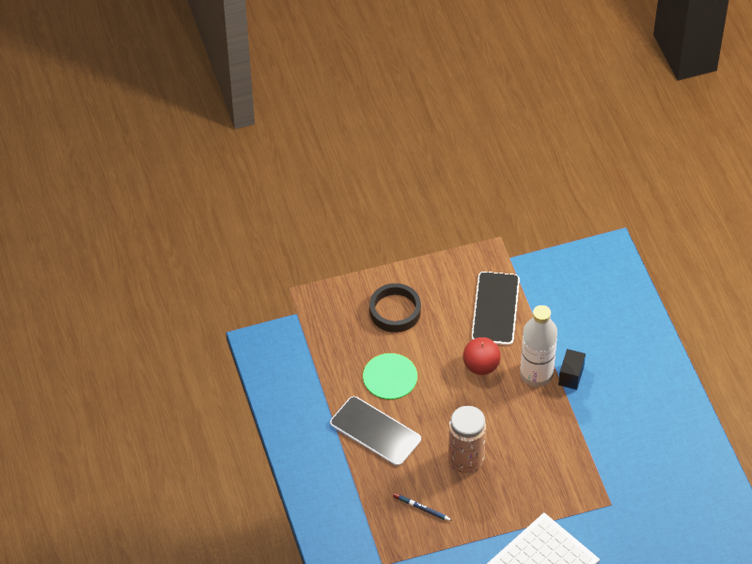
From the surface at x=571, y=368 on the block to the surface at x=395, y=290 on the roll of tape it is 0.37 m.
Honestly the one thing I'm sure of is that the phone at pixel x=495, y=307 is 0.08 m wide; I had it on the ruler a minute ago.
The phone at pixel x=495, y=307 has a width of 0.08 m.
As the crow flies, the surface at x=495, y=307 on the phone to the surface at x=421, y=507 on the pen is 0.47 m.
